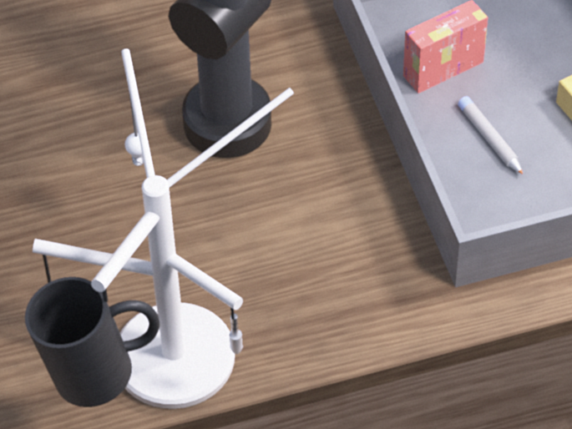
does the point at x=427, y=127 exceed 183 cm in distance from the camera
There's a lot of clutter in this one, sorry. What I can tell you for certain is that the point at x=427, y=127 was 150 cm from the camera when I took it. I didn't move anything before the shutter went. no
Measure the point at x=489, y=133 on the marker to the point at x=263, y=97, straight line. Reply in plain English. Going straight from the point at x=489, y=133 on the marker to the point at x=263, y=97 covers 18 cm.
